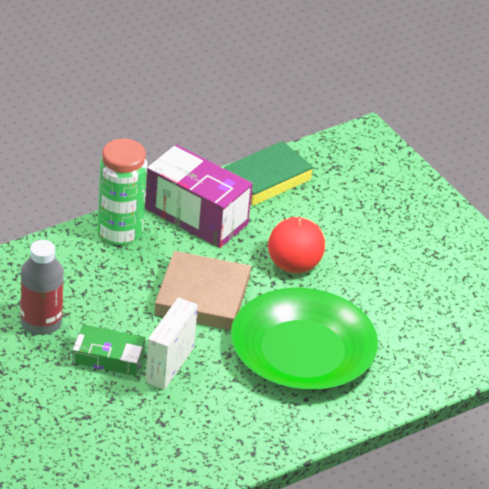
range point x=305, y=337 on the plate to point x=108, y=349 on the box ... 0.9 feet
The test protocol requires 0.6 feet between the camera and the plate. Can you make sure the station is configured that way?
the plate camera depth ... 9.7 feet
